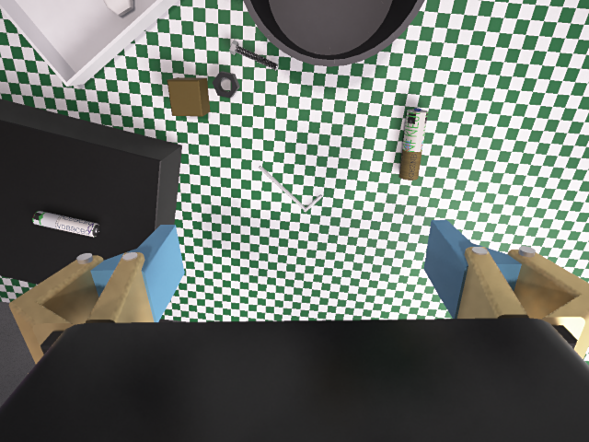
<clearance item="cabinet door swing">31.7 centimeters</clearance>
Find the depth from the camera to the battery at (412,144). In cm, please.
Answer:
Roughly 26 centimeters.
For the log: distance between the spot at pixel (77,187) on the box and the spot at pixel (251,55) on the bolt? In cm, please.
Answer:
Roughly 15.6 centimeters.
